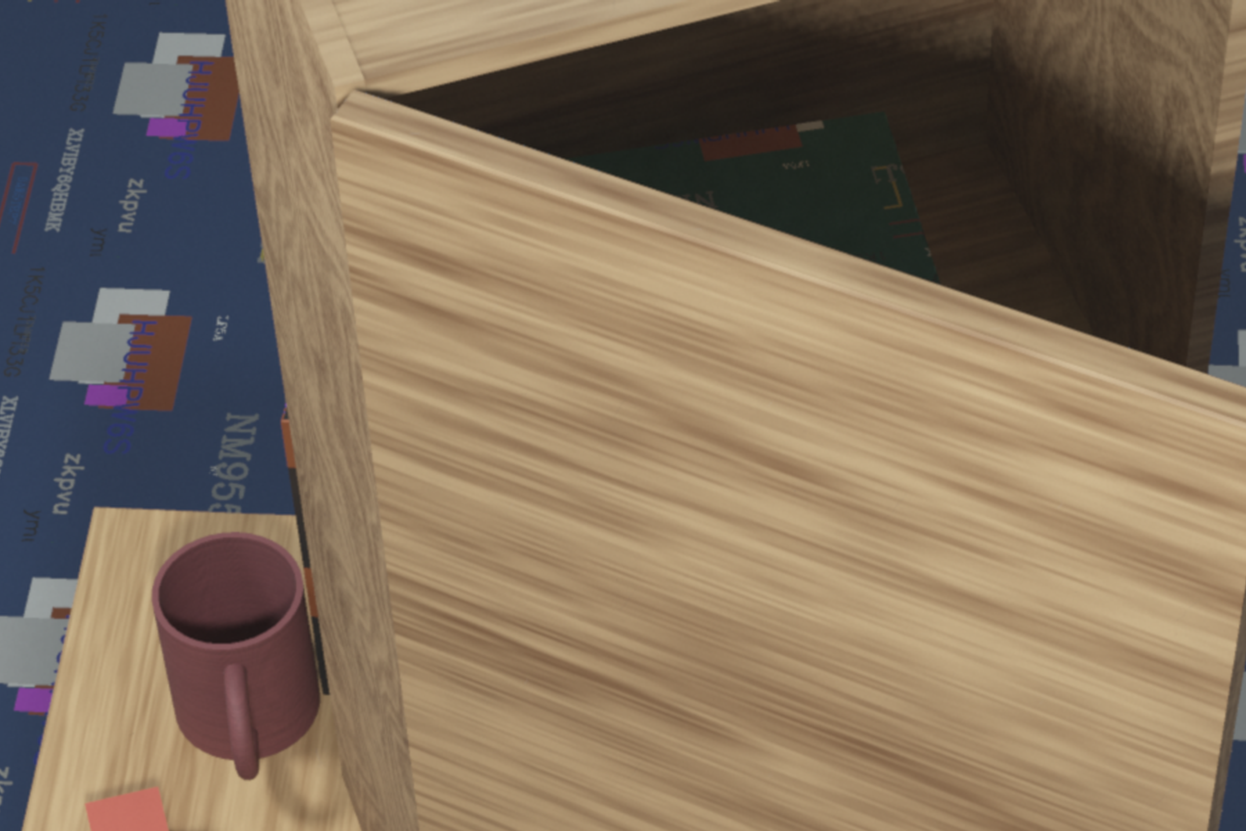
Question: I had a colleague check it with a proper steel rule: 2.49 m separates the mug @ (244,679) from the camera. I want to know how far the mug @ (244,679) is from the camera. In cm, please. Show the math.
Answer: Depth ≈ 249.0 cm (given)
There's nothing to calculate: the depth is 249.0 cm.
